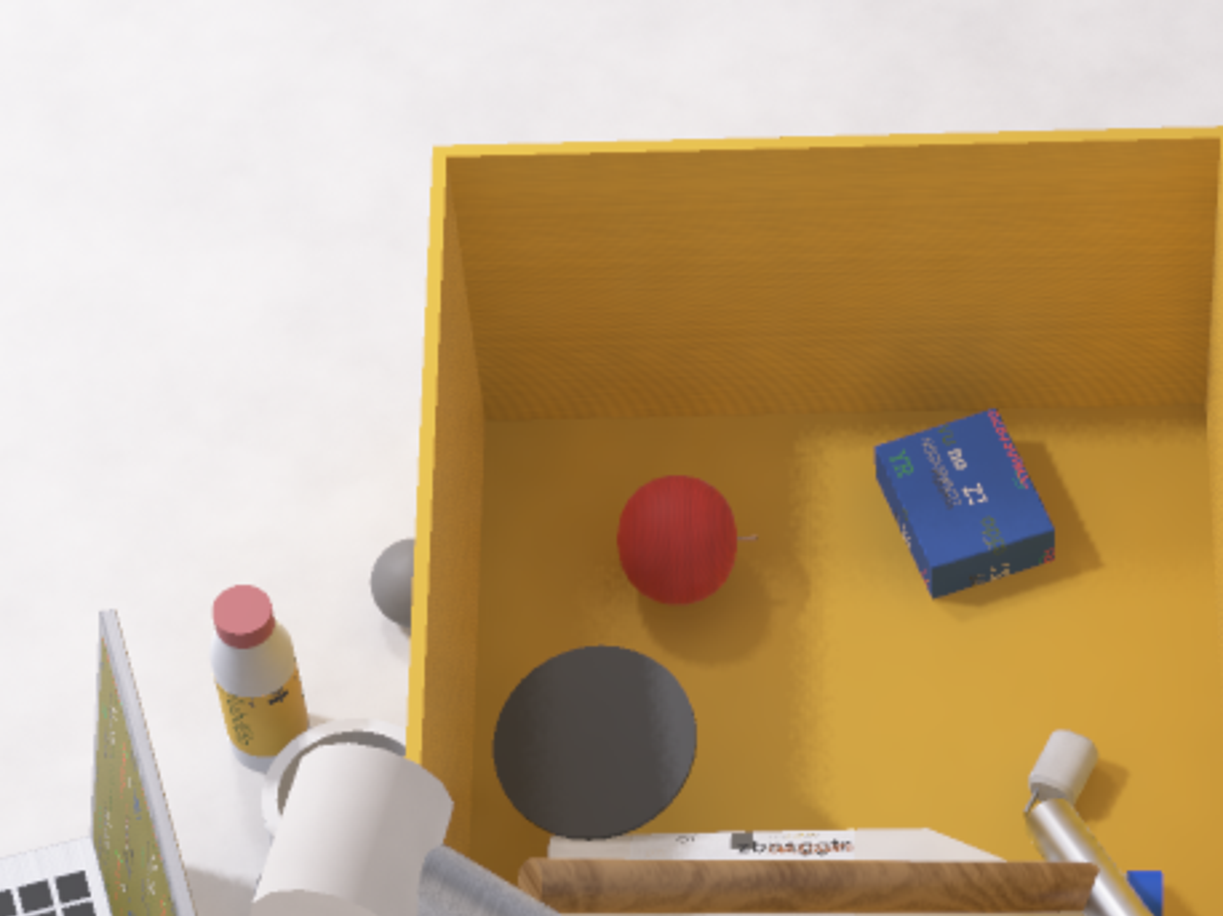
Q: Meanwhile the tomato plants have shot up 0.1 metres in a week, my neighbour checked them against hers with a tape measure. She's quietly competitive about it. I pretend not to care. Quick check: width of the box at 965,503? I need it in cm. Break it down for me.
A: Distance ≈ 263.8 cm
Edges: (903, 531), (1027, 473)
Span in the image = sqrt((1027 - 903)^2 + (531 - 473)^2) = 137 px
Focal length ≈ 5060 px
Actual span = distance * span in the image / focal length = 263.8 * 137 / 5060 = 7.1 cm
